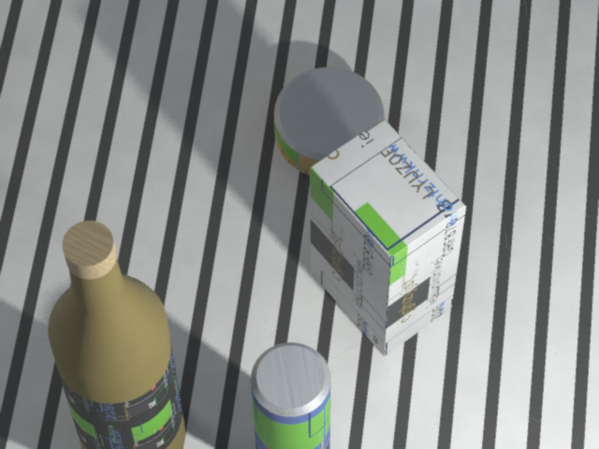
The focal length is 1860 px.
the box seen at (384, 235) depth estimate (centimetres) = 124.4
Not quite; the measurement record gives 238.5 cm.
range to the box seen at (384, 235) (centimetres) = 238.5
